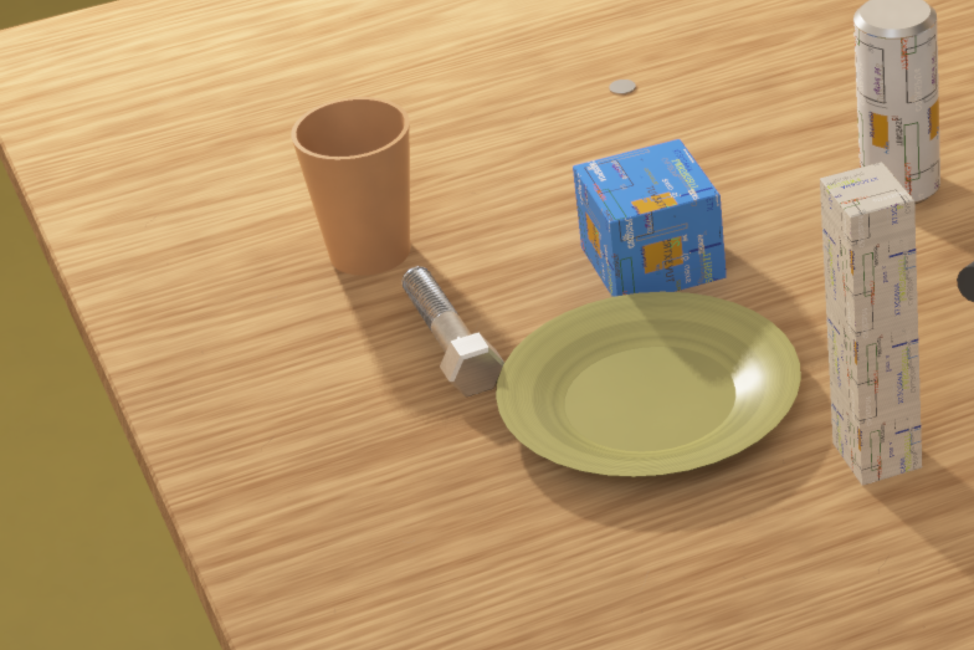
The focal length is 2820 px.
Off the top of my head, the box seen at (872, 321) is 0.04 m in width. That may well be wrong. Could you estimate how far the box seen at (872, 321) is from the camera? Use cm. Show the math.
Physical size ≈ 5.2 cm
Endpoints: (828, 326), (917, 322)
Size in pixels = √((917 − 828)² + (326 − 322)²) = 89 px
Distance from the camera = focal length × physical size ÷ size in pixels = 2820 × 5.2 ÷ 89 = 164.8 cm
